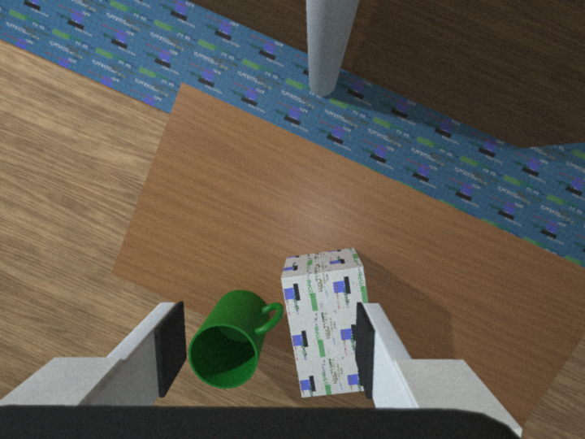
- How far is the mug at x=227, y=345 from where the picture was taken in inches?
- 19.2 in
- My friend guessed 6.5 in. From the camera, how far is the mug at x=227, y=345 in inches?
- 19.2 in
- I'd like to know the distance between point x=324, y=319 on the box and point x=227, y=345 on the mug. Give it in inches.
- 6.9 in
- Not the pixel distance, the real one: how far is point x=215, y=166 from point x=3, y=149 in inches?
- 12.6 in
